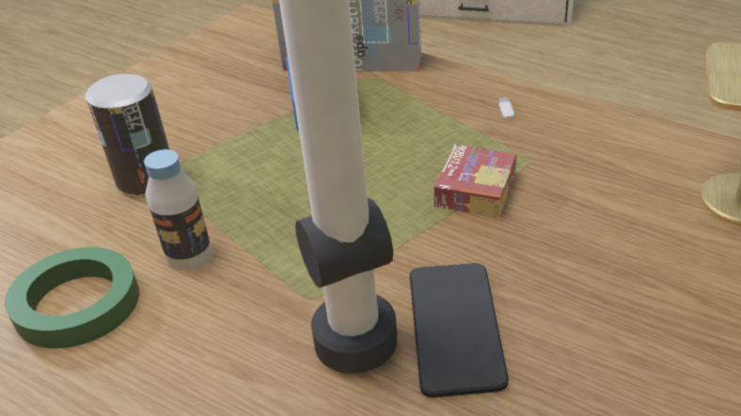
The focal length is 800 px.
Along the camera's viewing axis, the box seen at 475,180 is 34in out.
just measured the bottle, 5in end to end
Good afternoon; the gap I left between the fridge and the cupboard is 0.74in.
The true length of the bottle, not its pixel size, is 5in.
